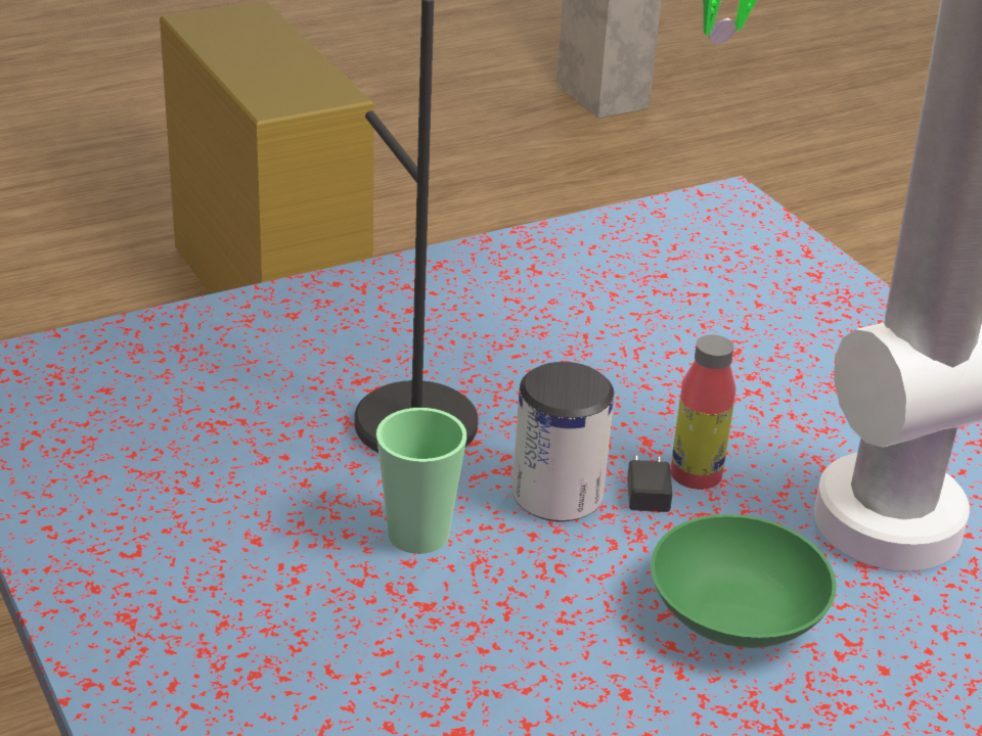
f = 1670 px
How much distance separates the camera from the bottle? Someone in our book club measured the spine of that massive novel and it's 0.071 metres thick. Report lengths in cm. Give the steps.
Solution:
Actual size ≈ 4.3 cm
Endpoints: (678, 408), (731, 416)
Apparent size = √((731 - 678)² + (416 - 408)²) = 54 px
Distance from the camera = focal length · actual size / apparent size = 1670 · 4.3 / 54 = 133.0 cm
